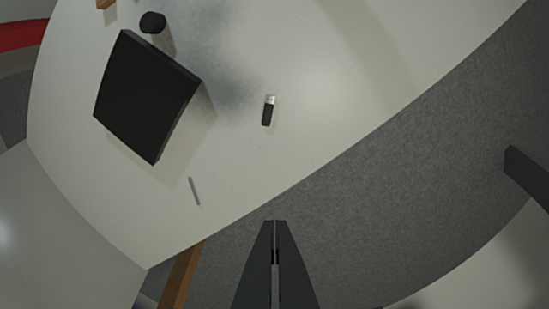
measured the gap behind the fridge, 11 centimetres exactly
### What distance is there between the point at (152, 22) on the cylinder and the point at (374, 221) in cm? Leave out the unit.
192.3

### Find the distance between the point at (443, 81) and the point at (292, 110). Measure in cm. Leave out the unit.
145

